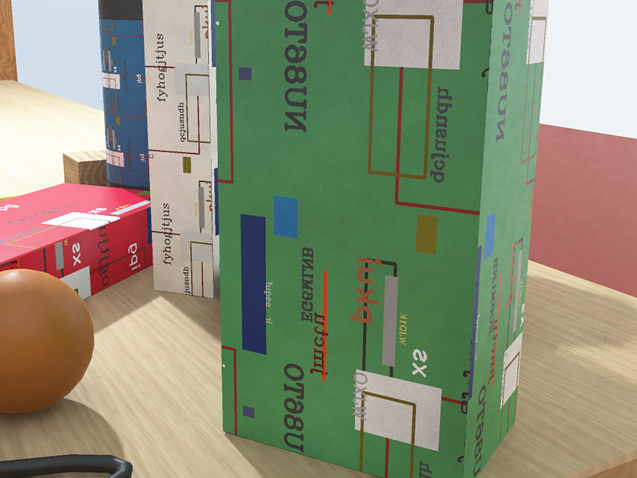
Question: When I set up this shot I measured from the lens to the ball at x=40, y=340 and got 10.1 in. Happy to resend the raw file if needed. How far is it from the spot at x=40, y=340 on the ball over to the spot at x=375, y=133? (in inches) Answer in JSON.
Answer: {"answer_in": 4.8}

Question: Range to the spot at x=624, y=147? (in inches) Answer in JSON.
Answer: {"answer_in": 166.6}

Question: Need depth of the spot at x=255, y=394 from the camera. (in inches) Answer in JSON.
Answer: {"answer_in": 10.1}

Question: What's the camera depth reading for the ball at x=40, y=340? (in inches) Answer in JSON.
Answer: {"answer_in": 10.1}

